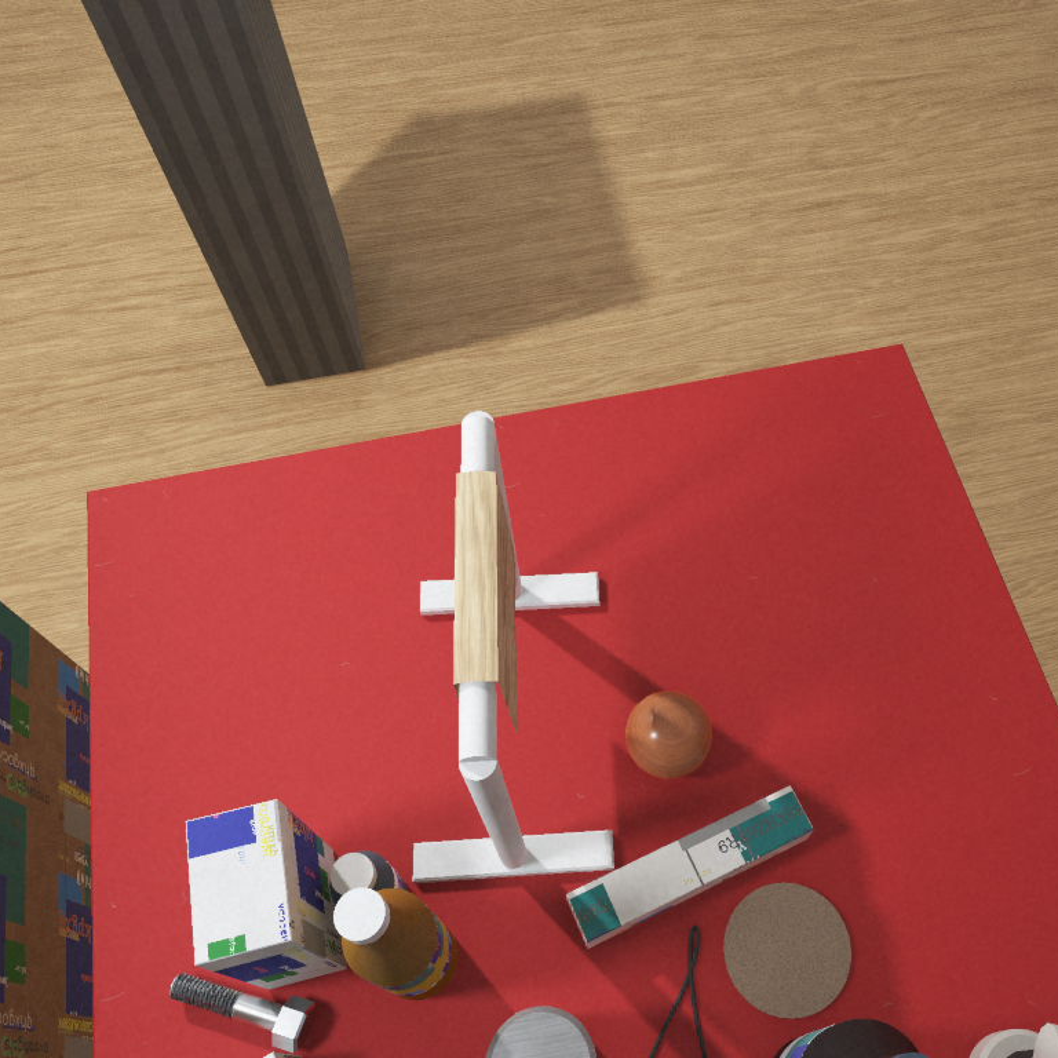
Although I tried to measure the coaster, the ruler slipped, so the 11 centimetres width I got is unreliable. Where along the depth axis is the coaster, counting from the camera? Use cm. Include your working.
Actual size ≈ 10.0 cm
Edges: (723, 951), (850, 951)
Size in pixels = 850 - 723 = 127 px
Focal length ≈ 1090 px
Depth = focal length · actual size / size in pixels = 1090 · 10.0 / 127 = 85.8 cm
